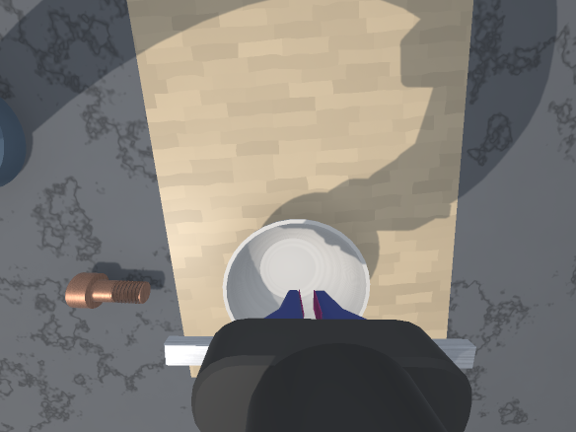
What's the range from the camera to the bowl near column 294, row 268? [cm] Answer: 23 cm, roughly.
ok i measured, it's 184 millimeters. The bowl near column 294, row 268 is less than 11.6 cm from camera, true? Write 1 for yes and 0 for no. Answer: 0
